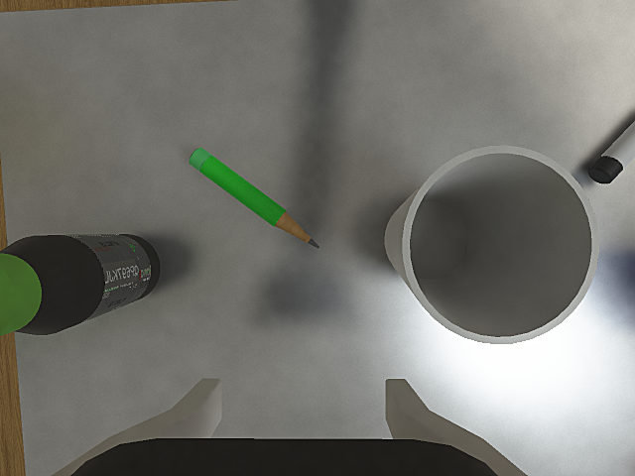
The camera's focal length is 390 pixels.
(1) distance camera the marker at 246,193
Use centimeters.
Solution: 23.2 centimetres
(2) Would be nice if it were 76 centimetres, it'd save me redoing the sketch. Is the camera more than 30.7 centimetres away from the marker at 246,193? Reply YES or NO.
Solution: NO
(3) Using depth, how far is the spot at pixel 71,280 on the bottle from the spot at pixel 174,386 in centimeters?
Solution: 11.7 centimetres
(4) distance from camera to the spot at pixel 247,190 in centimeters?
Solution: 23.2 centimetres
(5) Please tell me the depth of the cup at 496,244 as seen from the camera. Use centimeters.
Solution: 21.4 centimetres
